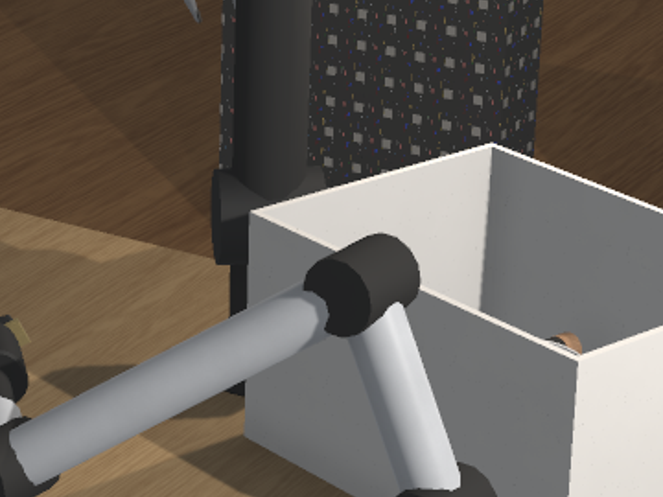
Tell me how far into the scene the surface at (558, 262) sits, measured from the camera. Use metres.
2.54 meters
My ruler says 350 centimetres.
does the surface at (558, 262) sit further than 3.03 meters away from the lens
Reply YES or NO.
YES
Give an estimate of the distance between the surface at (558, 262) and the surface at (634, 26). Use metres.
5.52 meters
